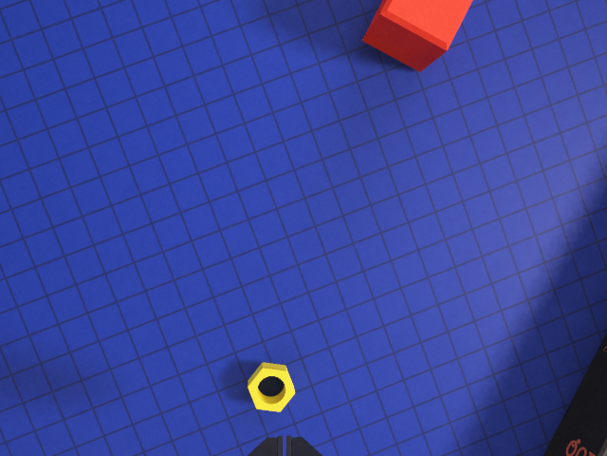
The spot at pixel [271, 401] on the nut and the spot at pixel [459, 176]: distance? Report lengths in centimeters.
9.3
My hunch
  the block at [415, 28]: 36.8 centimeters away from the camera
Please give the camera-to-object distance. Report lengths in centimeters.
15.3
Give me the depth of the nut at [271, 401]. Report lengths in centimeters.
17.7
